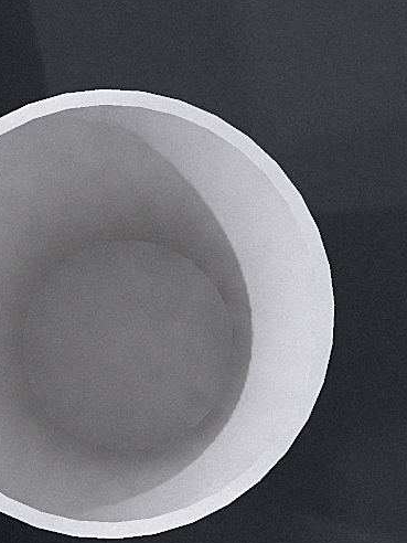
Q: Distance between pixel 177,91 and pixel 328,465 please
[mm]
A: Around 106 mm, point to point.
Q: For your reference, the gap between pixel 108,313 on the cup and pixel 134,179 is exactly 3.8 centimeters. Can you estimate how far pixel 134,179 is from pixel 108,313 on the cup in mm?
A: You said it's 38 mm.
